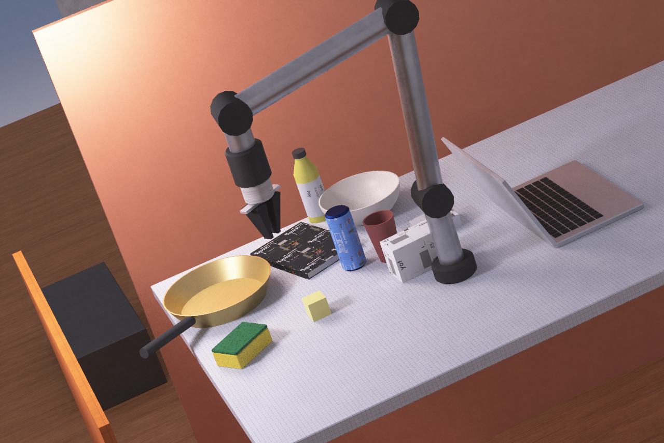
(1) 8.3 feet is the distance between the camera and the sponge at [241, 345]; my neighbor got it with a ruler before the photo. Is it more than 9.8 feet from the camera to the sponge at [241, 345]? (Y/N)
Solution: N
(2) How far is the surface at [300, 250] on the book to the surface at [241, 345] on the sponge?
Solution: Going straight from the surface at [300, 250] on the book to the surface at [241, 345] on the sponge covers 1 foot.
